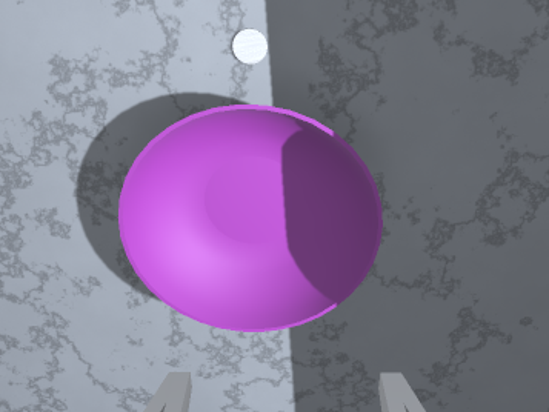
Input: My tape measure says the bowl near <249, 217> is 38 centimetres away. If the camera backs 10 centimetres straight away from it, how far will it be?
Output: 48 centimetres
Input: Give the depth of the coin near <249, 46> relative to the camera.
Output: approximately 32.8 centimetres
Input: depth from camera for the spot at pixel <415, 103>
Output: approximately 34.5 centimetres
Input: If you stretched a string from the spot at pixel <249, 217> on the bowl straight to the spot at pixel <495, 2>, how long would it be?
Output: approximately 19.6 centimetres
